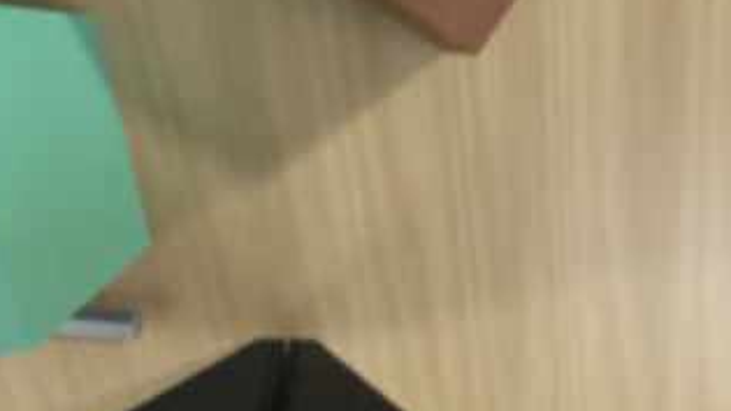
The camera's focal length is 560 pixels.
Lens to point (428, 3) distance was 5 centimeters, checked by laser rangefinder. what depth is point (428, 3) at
5 centimeters
